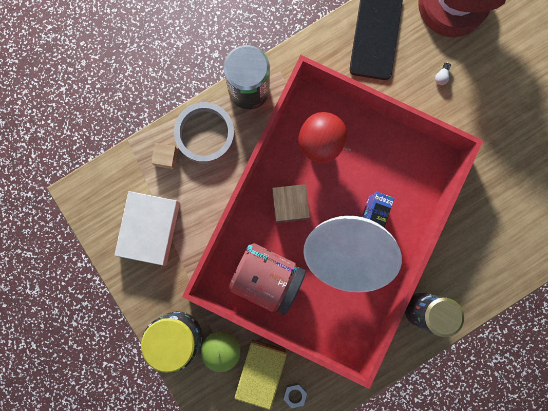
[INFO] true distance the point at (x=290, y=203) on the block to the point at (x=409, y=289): 21.4 cm
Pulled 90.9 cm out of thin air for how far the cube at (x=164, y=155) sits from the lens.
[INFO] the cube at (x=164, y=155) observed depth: 95.6 cm
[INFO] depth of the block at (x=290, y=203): 93 cm
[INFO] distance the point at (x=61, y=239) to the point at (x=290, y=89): 118.8 cm
